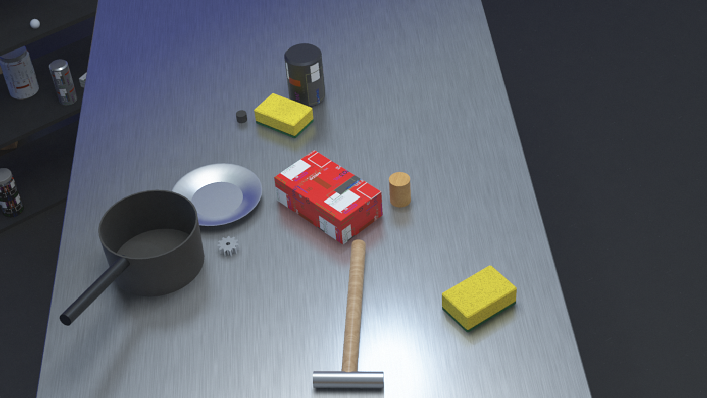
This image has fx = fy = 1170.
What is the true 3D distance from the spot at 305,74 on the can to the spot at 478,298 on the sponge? 0.64 meters.
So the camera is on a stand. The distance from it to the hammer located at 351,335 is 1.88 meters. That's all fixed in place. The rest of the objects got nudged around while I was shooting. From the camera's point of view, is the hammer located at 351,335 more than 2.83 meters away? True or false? False.
